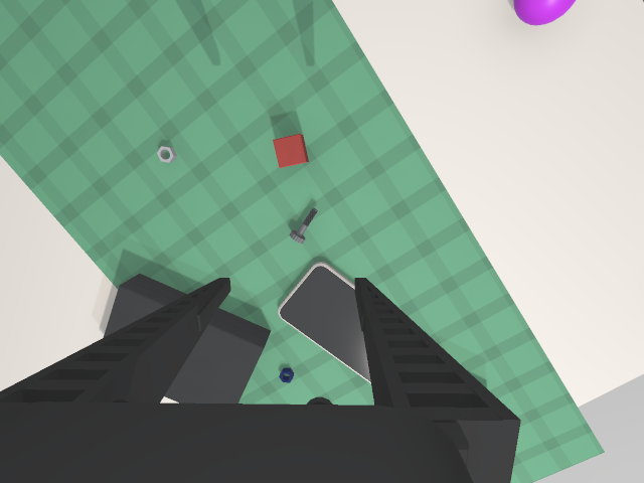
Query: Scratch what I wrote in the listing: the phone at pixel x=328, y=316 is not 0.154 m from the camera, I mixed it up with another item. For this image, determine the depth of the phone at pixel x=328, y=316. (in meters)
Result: approx. 0.315 m
